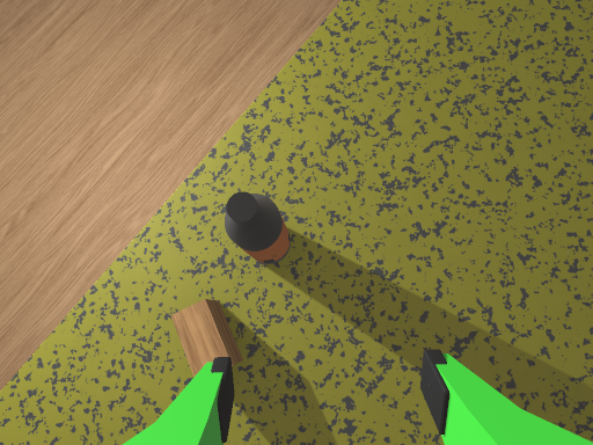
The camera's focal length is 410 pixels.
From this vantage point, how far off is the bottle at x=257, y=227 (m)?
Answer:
0.412
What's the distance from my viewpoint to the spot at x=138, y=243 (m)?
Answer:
0.583
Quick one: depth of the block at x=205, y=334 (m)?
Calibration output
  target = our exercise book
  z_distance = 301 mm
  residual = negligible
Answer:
0.484
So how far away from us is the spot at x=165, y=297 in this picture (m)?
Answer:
0.562
